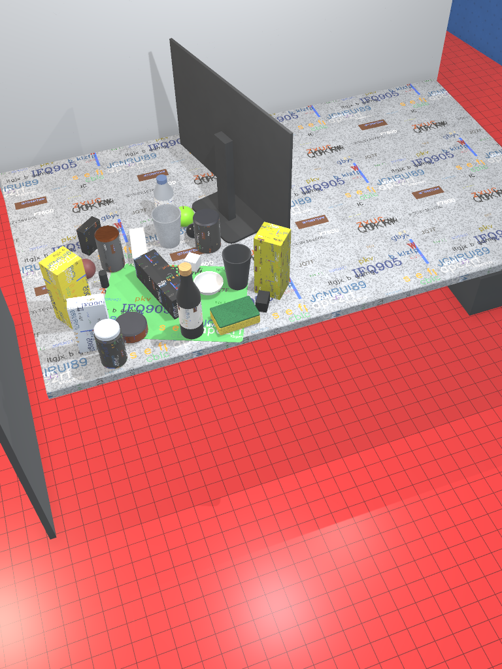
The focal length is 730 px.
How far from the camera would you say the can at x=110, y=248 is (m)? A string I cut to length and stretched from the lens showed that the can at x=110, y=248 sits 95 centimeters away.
0.95m
